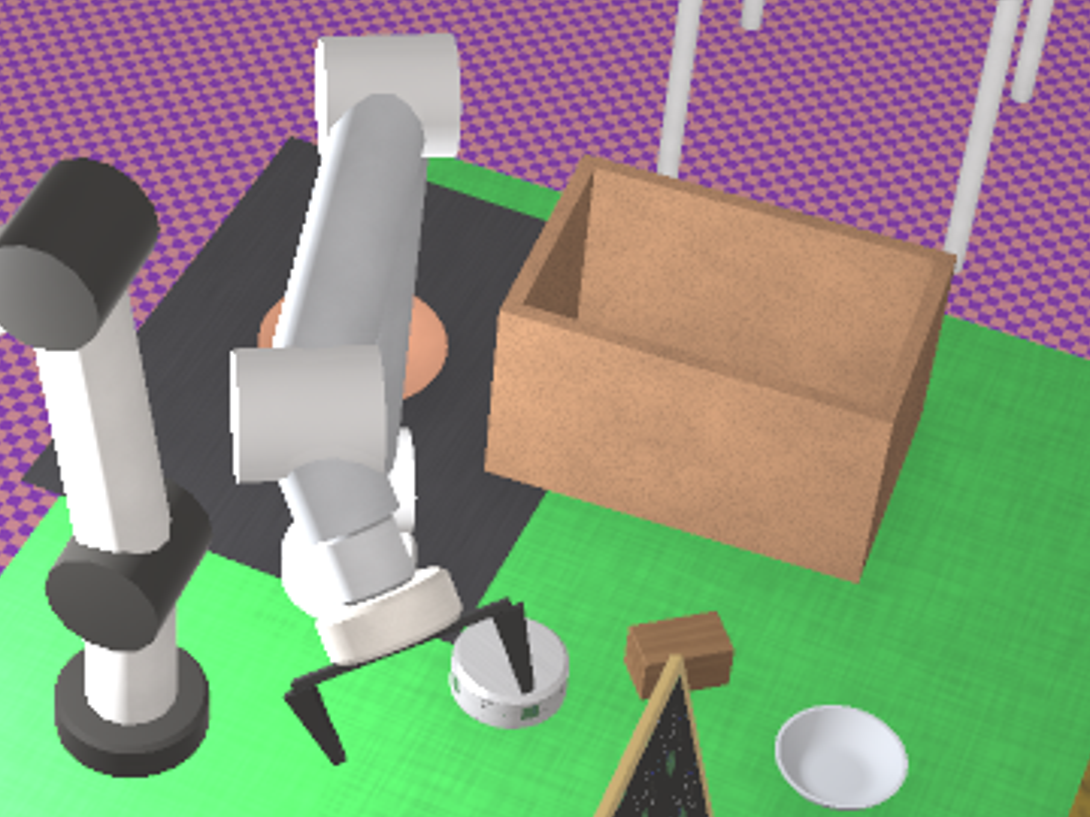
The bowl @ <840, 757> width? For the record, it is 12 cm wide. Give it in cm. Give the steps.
Real span = 12.0 cm, as given
So the width is 12.0 cm.
